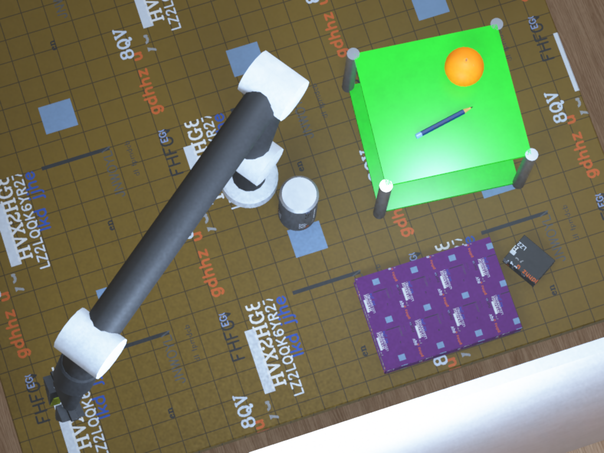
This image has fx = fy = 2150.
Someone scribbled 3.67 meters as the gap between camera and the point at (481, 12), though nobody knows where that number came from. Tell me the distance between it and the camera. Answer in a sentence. It's about 3.81 meters away.
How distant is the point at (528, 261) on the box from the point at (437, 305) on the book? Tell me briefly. Just about 0.18 meters.
